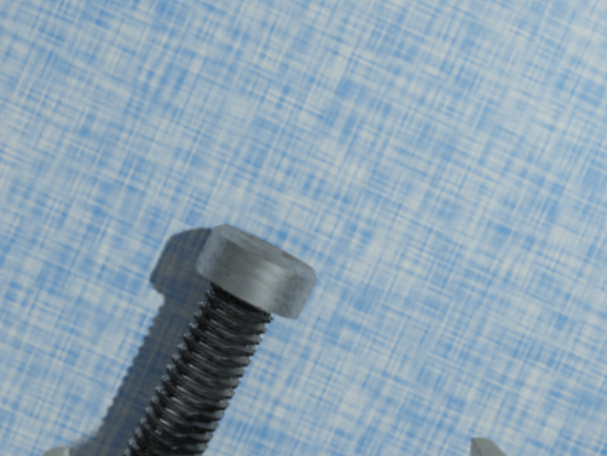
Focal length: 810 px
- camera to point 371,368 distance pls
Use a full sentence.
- The camera is separated from point 371,368 by 23.3 cm.
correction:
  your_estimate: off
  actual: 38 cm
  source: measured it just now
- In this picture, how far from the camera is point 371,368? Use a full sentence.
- Along the camera's viewing axis, point 371,368 is 38 cm out.
